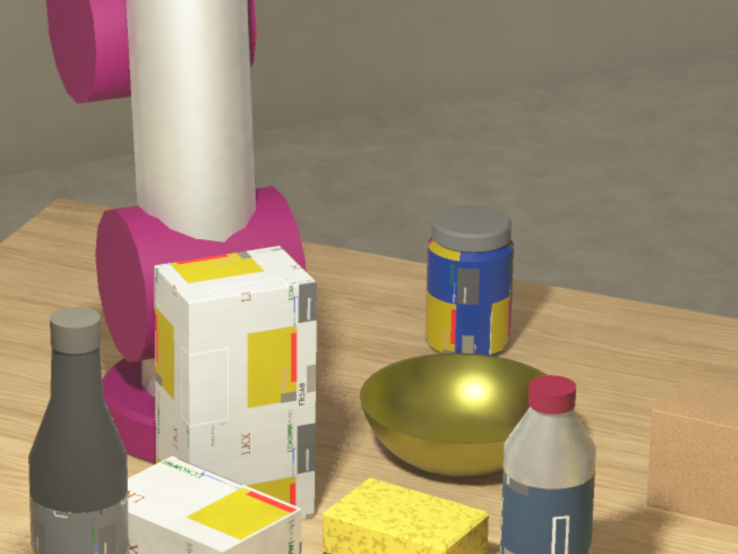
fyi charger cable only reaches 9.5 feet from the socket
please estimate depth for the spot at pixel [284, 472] 7.6 feet
